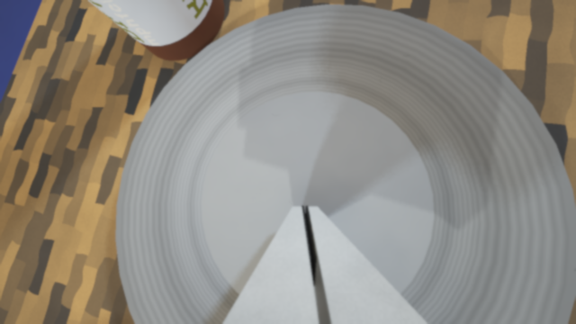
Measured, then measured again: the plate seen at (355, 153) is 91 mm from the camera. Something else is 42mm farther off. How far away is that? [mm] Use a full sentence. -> That would be 133mm.
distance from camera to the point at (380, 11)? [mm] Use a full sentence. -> The depth of the point at (380, 11) is 90mm.
